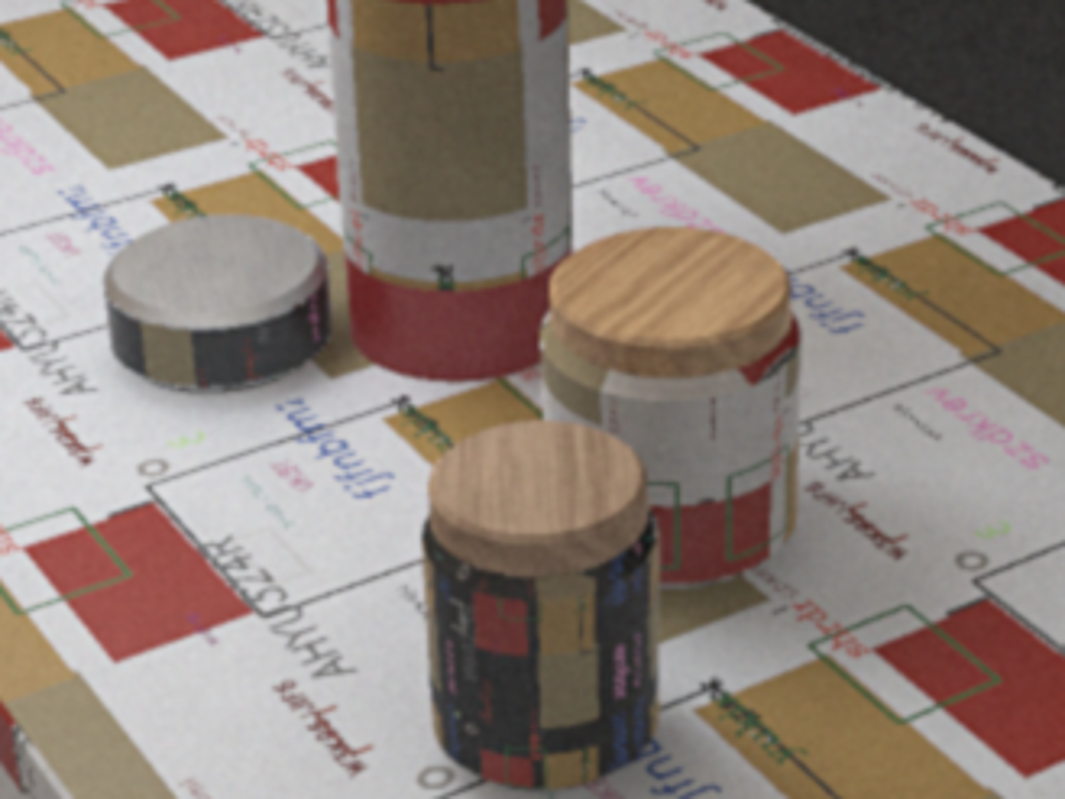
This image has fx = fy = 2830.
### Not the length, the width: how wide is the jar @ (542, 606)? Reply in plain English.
The physical width of the jar @ (542, 606) comes out to 6.9 centimetres.

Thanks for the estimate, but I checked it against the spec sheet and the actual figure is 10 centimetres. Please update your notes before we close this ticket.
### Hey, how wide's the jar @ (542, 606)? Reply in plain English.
In reality, the jar @ (542, 606) is 10 centimetres wide.

